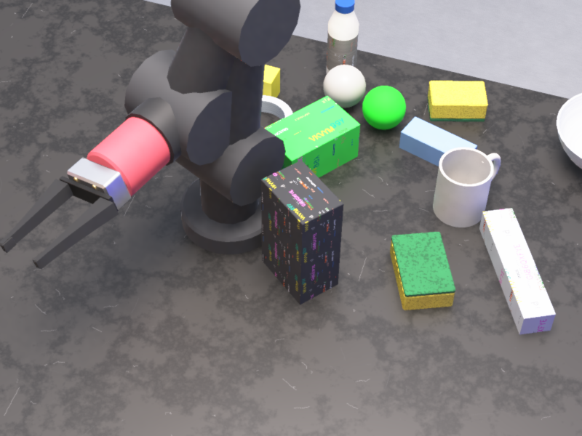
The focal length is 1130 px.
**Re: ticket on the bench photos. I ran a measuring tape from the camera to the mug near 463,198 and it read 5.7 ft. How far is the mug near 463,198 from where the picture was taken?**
5.7 ft

